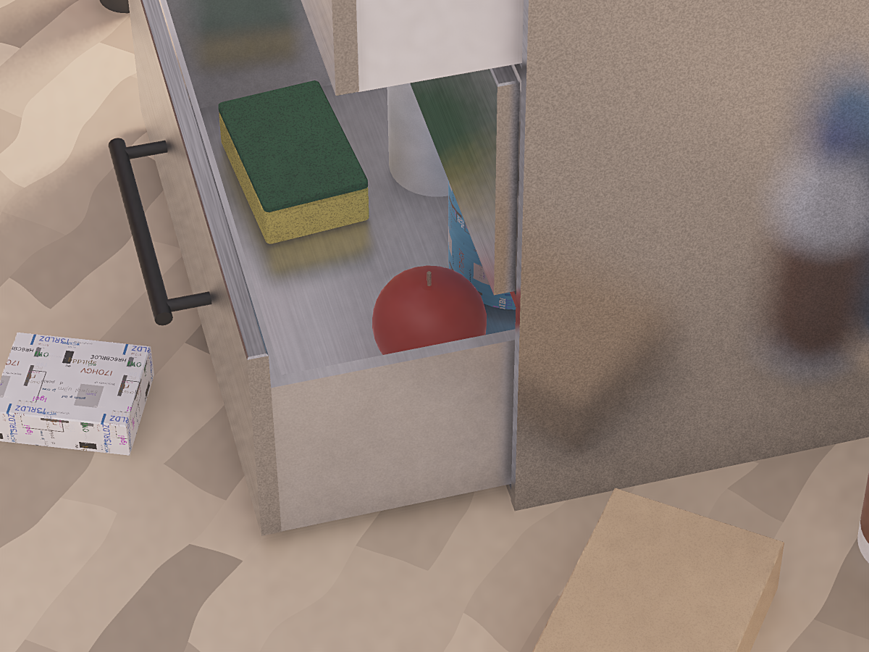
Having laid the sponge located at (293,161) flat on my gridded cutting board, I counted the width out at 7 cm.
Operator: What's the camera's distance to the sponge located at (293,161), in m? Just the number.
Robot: 1.56
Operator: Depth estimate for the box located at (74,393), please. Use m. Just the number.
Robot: 1.46
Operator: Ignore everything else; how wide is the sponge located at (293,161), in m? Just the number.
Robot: 0.07
